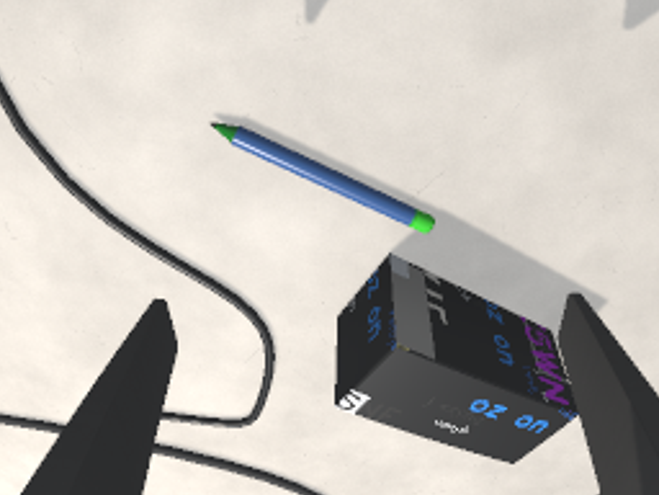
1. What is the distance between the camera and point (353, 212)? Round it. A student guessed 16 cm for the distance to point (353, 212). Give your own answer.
~21 cm
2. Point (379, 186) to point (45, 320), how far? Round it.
~17 cm
